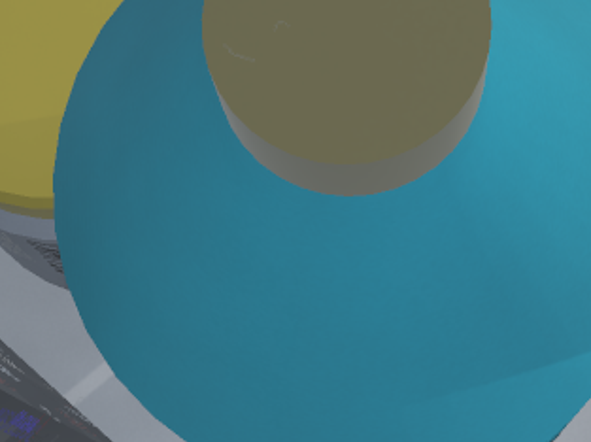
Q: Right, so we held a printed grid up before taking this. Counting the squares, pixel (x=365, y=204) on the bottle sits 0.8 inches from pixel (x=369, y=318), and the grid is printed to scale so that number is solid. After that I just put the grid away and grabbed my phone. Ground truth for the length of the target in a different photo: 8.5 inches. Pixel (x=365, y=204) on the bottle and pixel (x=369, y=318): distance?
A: 0.8 inches
